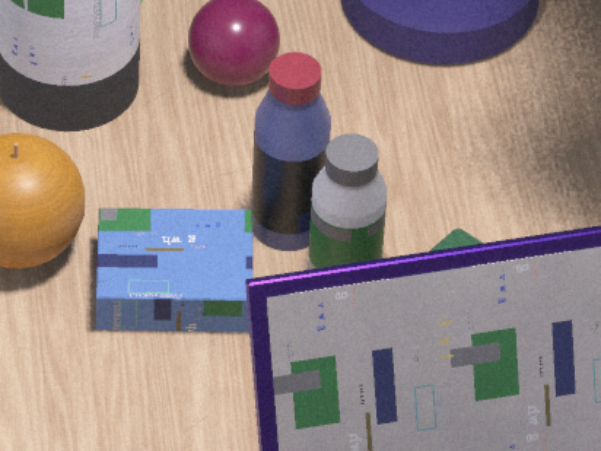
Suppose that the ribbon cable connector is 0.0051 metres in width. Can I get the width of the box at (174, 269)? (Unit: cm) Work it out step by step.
Distance from the camera: about 221.3 cm
Opposite edges: (98, 268), (253, 271)
Span in the image = sqrt((253 - 98)^2 + (271 - 268)^2) = 155 px
Focal length: about 3820 px
Physical span = distance from the camera * span in the image / focal length = 221.3 * 155 / 3820 = 9.0 cm
